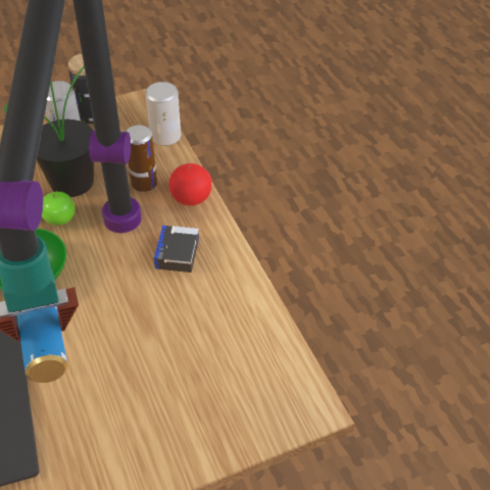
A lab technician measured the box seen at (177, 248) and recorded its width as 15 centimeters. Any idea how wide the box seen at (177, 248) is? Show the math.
True size ≈ 15.0 cm, as given
There's nothing to calculate: the width is 15.0 cm.
